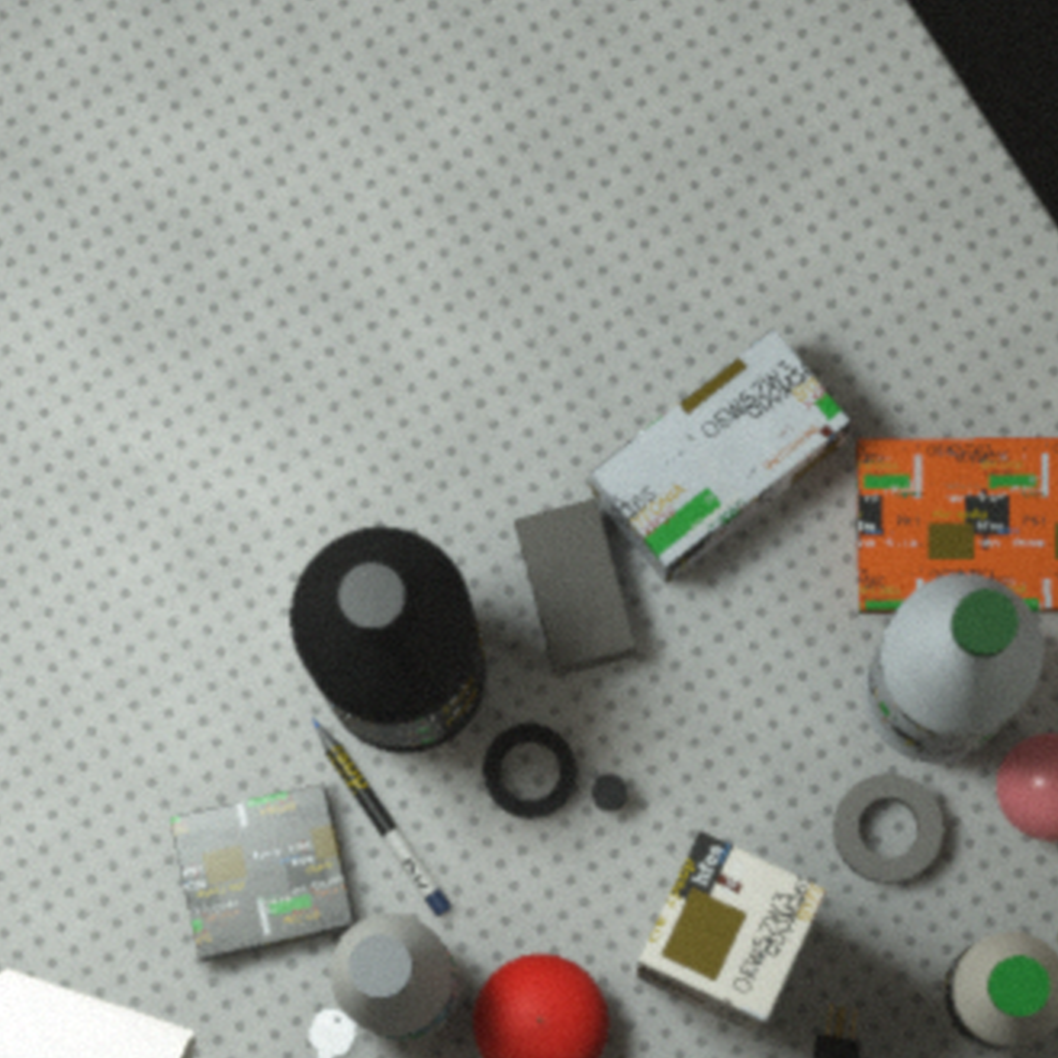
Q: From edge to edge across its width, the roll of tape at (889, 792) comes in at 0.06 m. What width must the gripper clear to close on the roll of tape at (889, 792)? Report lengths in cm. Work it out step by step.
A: True size ≈ 6.0 cm (from the question)
Answer: 6.0 cm
